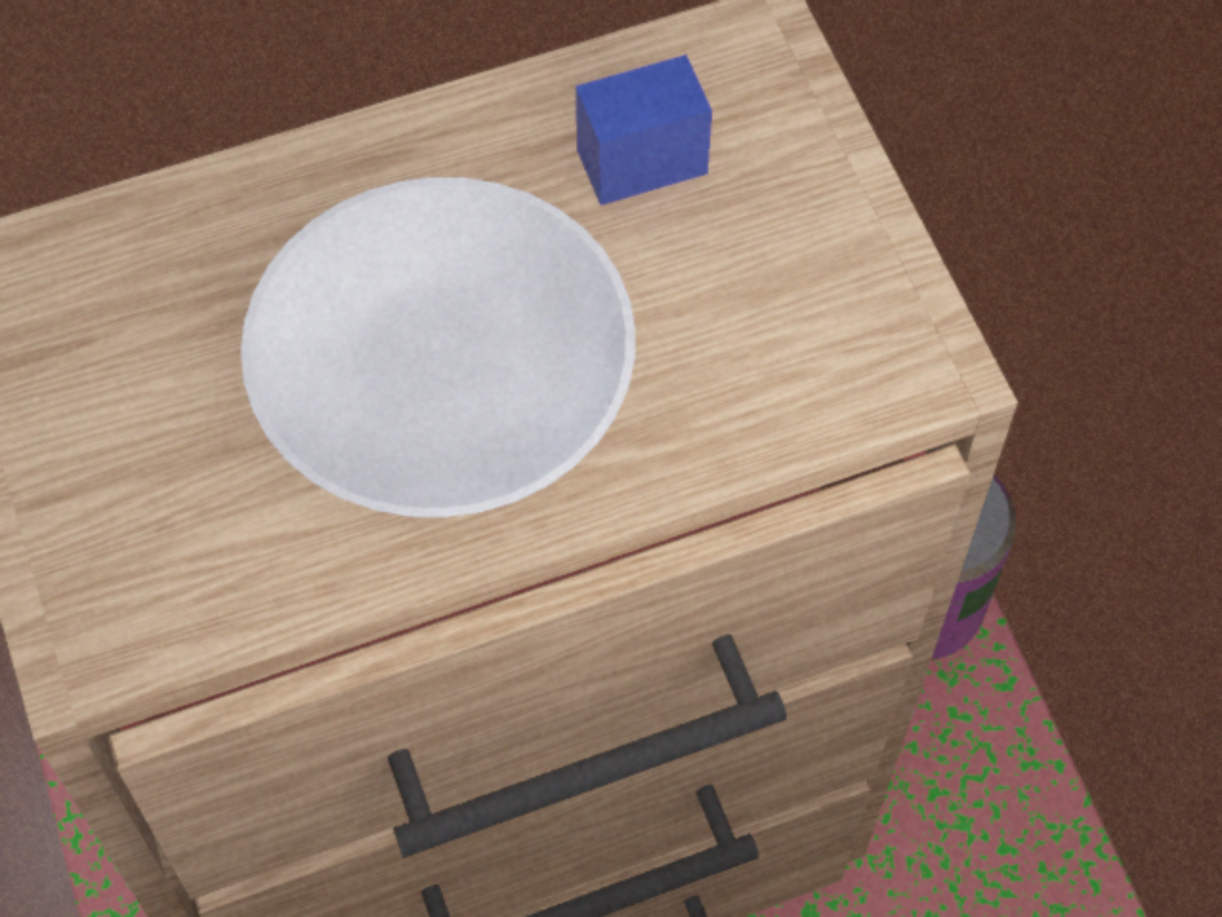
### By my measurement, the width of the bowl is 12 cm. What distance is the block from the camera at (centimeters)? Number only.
71.1

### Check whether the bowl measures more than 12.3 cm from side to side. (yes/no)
no

